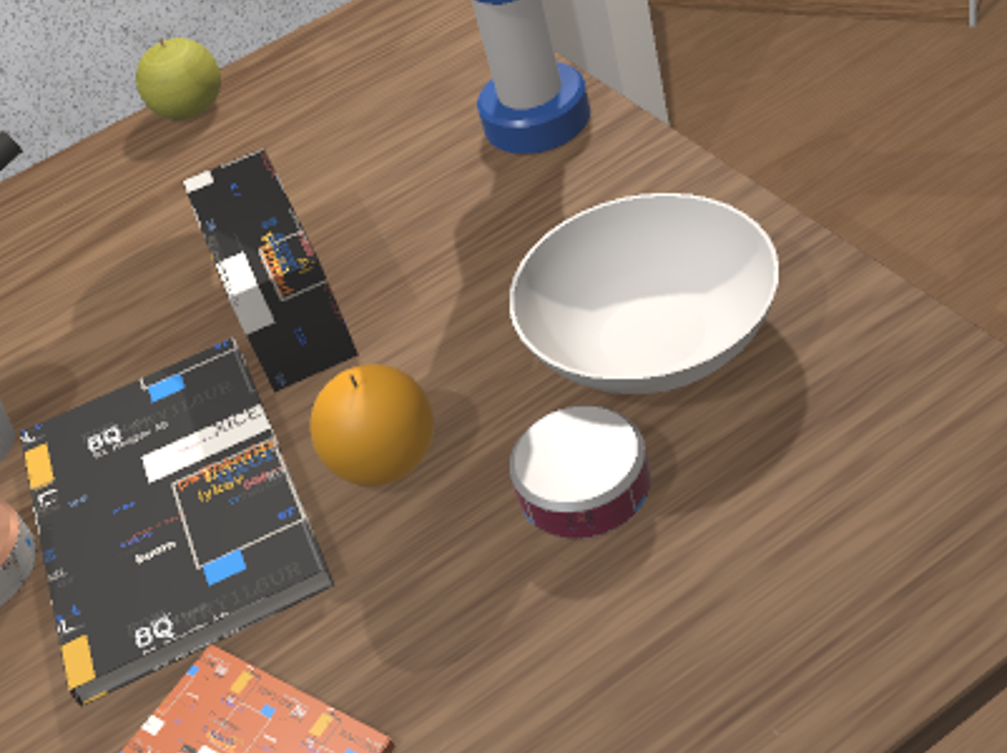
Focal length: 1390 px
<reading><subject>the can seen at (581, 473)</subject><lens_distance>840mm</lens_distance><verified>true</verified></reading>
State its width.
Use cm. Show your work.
Depth = 84.0 cm (given)
Edge pixels: (516, 488), (645, 456)
Apparent size = √((645 - 516)² + (488 - 456)²) = 133 px
Real size = depth · apparent size / focal length = 84.0 · 133 / 1390 = 8.0 cm
